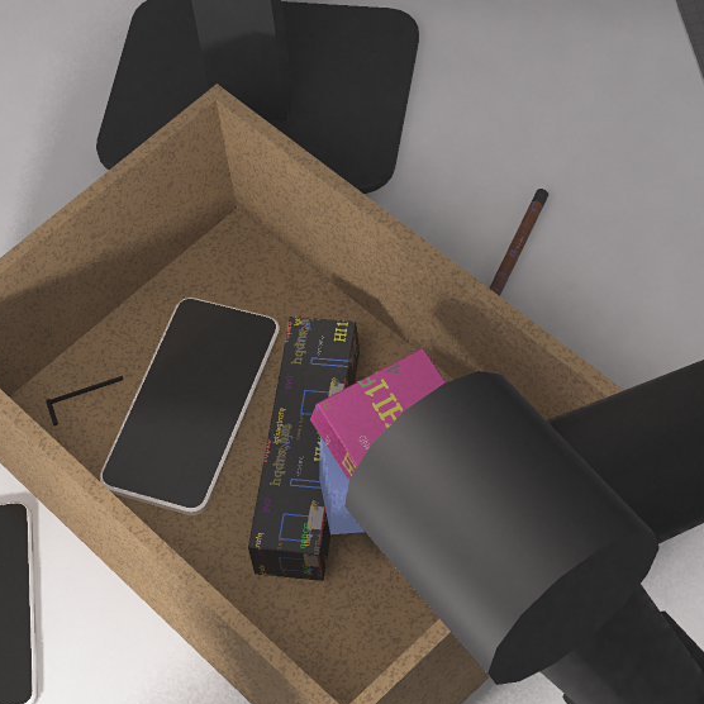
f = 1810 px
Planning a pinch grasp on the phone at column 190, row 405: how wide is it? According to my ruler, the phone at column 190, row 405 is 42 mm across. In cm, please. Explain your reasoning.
Physical size ≈ 4.2 cm, as given
Answer: 4.2 cm
